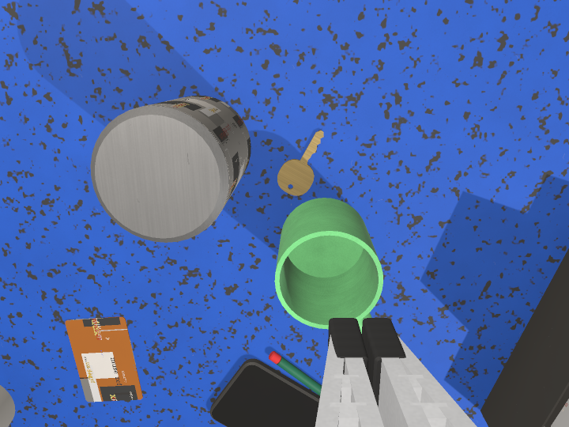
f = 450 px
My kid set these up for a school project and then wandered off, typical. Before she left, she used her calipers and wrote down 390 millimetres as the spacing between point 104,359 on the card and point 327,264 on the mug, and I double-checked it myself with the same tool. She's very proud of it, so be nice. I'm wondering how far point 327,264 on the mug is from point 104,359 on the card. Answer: 390 millimetres
